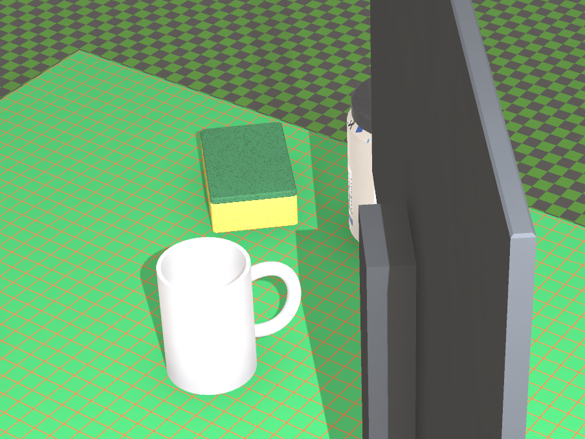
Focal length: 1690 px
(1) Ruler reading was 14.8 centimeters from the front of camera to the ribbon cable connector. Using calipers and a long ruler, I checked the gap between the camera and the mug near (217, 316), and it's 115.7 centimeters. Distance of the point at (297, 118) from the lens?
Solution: ~291.1 centimeters.
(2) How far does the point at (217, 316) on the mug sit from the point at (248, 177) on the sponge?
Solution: ~22.4 centimeters.
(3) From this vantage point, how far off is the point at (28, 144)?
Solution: ~147.5 centimeters.
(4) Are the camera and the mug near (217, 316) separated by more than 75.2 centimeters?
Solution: Yes.
